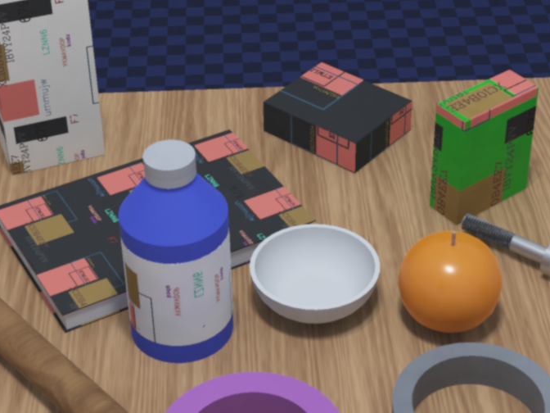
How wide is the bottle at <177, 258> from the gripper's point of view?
Around 2.5 inches
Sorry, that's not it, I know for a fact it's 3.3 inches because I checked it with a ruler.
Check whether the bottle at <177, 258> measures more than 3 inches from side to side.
Yes
